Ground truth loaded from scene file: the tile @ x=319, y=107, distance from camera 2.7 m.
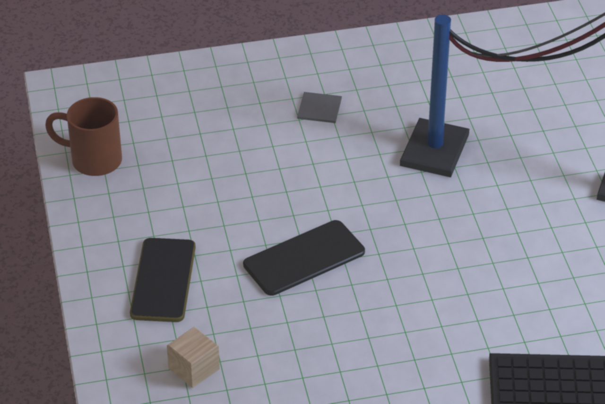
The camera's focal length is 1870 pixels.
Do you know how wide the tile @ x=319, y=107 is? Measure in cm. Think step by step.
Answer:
Depth = 270.0 cm (given)
Opposite edges: (300, 105), (338, 109)
Size in pixels = √((338 − 300)² + (109 − 105)²) = 38 px
Actual size = depth × size in pixels / focal length = 270.0 × 38 / 1870 = 5.5 cm
